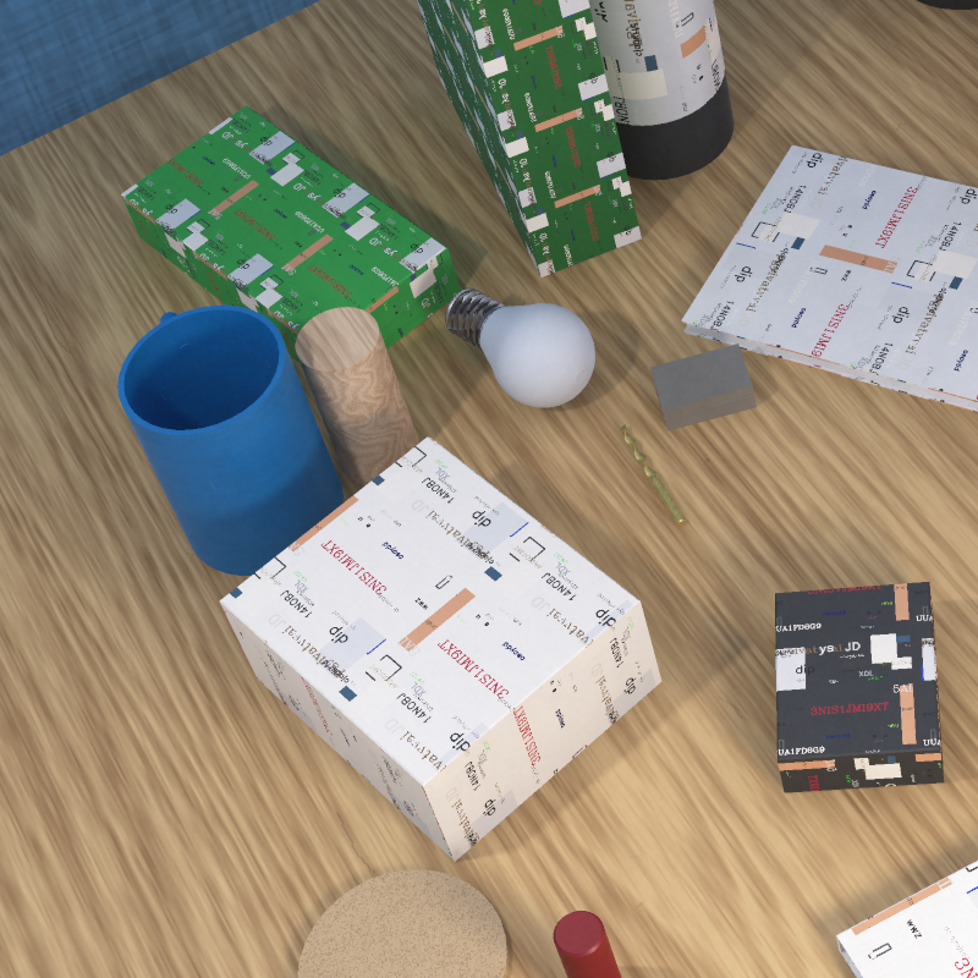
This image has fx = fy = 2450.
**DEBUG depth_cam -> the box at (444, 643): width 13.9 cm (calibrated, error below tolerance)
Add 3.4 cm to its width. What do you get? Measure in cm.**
That comes to 17.3 cm.

